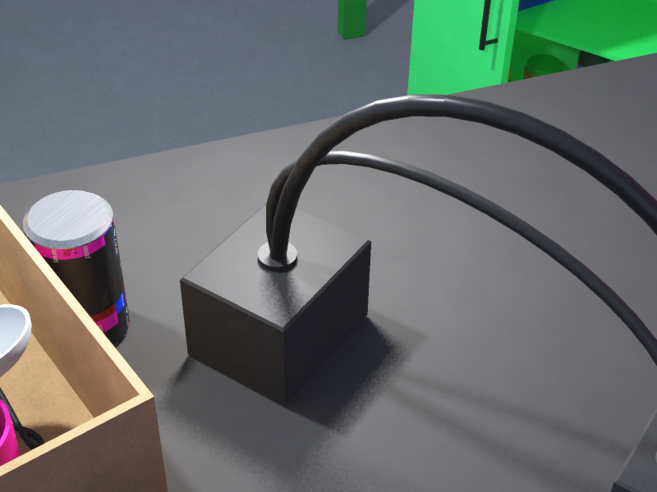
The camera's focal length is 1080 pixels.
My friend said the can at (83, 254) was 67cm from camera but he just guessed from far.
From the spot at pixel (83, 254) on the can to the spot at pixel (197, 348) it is 12.2cm.
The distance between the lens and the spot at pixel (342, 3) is 289.7cm.
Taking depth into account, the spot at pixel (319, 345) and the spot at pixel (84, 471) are 22.6cm apart.
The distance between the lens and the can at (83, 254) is 78.9cm.
